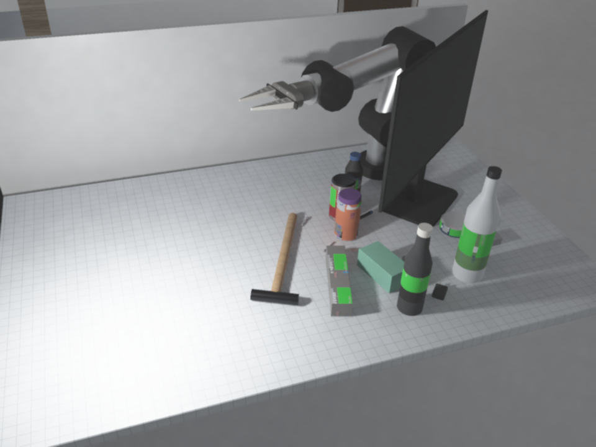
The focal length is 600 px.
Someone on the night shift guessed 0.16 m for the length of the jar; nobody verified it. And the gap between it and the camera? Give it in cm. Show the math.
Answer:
True size ≈ 13.9 cm
Edge pixels: (345, 240), (350, 188)
Size in the image = √((350 - 345)² + (240 - 188)²) = 52 px
Distance from the camera = focal length × true size / size in the image = 600 × 13.9 / 52 = 160.4 cm
